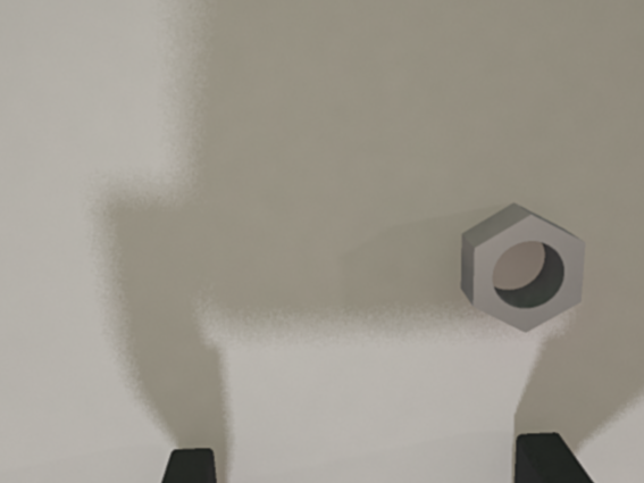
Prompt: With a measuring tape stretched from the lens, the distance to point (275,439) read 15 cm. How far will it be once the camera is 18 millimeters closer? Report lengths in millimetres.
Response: 132

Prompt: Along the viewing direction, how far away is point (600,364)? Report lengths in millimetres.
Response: 147

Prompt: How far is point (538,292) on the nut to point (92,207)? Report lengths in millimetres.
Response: 94

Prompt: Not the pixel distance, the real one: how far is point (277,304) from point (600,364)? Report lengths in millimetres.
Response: 73

